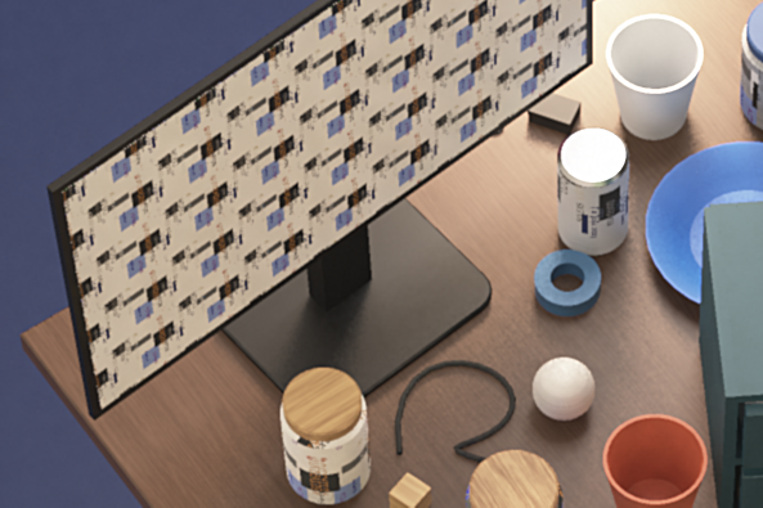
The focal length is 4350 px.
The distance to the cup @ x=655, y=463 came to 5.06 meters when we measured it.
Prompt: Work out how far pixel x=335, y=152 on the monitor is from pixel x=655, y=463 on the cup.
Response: About 0.53 meters.

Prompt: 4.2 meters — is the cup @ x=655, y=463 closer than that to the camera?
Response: No.

